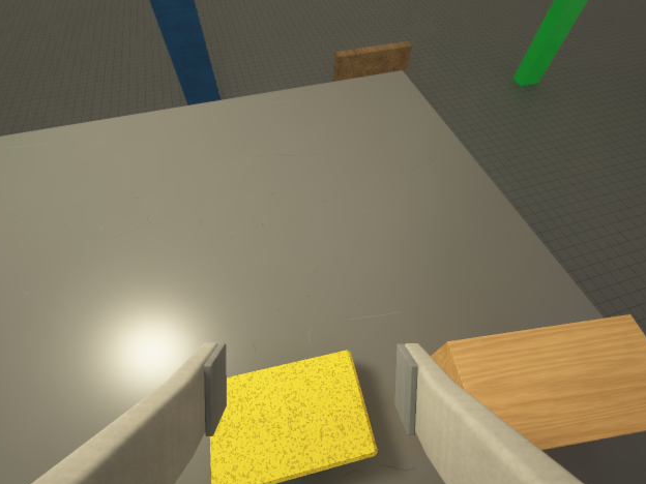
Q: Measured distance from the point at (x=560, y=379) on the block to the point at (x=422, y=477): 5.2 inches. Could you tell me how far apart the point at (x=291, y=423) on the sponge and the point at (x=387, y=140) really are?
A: Approx. 15.2 inches.
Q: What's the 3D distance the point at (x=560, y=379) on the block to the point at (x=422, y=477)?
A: 5.2 inches.
